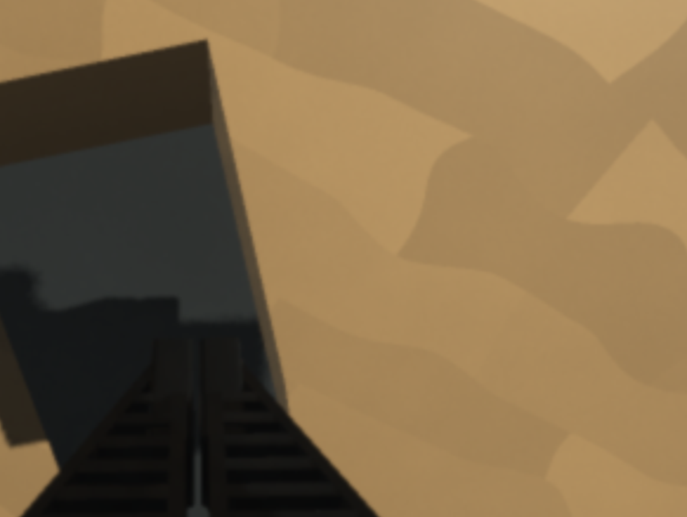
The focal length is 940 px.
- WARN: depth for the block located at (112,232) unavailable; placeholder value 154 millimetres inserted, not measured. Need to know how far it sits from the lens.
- The camera is 125 millimetres from the block located at (112,232).
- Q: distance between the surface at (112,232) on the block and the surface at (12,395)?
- Looks like 68 millimetres.
